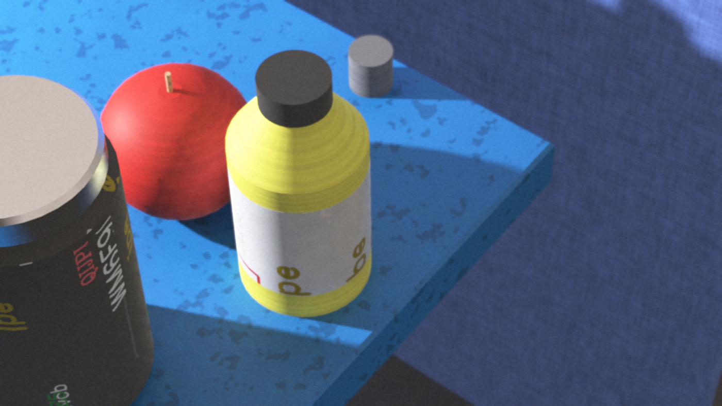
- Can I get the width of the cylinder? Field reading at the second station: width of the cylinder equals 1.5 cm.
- 1.5 cm.
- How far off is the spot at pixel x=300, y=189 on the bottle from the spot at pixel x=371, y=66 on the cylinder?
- 10.5 cm.
